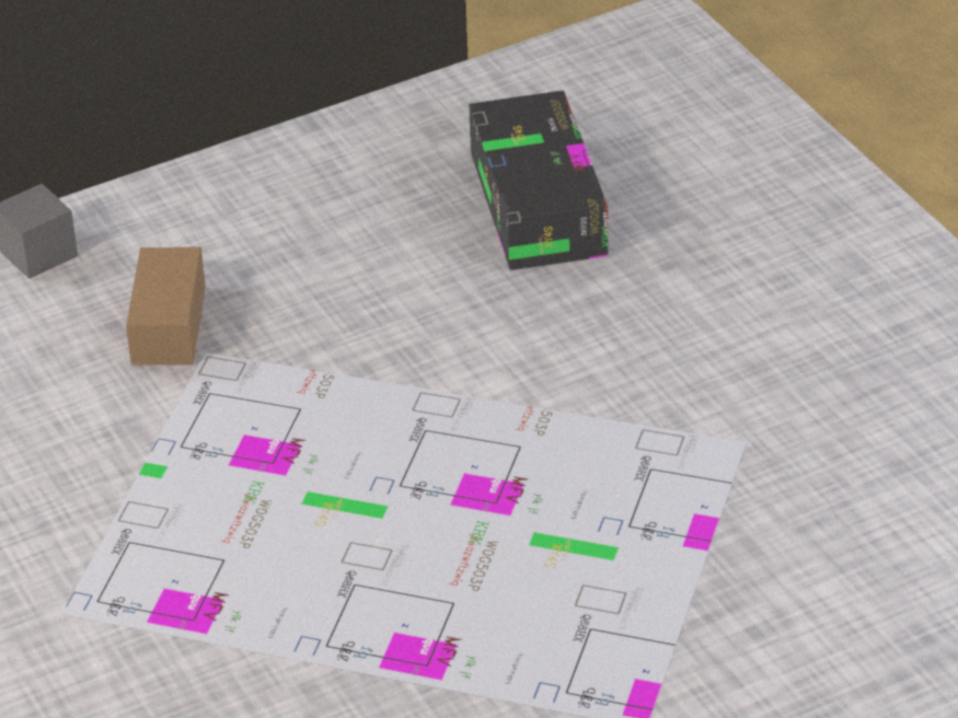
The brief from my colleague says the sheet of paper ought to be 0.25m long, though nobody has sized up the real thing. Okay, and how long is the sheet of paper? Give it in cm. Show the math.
Depth ≈ 163.1 cm
Edges: (137, 476), (695, 585)
Size in pixels = √((695 − 137)² + (585 − 476)²) = 569 px
Focal length ≈ 3230 px
Real size = depth × size in pixels ÷ focal length = 163.1 × 569 ÷ 3230 = 28.7 cm
